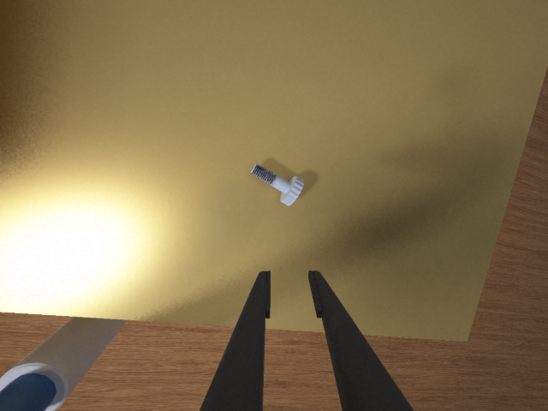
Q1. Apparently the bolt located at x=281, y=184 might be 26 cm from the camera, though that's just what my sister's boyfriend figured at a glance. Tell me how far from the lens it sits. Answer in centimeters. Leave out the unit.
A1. 31.9

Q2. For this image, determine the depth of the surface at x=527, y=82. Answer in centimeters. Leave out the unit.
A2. 42.4

